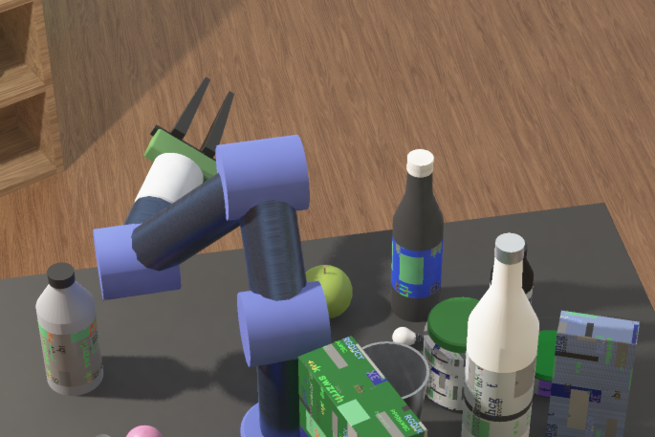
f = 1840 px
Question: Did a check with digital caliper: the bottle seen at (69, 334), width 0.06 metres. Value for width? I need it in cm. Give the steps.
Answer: Real span = 6.0 cm, as given
No estimate is needed, so the answer is 6.0 cm.
